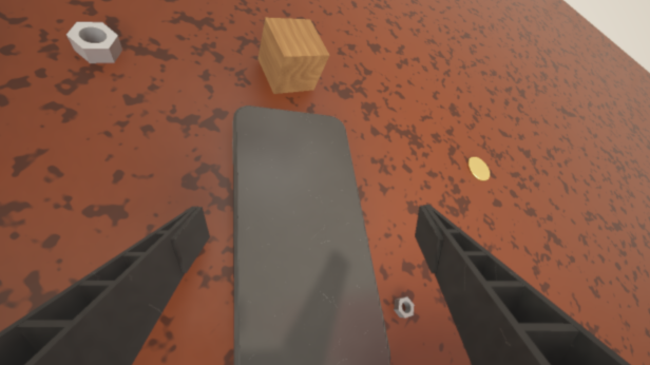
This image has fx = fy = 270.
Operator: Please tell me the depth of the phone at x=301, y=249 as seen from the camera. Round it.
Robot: 14 centimetres.
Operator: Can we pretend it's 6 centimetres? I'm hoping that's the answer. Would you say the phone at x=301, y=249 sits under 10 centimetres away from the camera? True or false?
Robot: False.
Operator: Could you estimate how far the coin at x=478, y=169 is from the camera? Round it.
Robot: 23 centimetres.
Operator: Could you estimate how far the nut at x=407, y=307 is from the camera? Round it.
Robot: 15 centimetres.
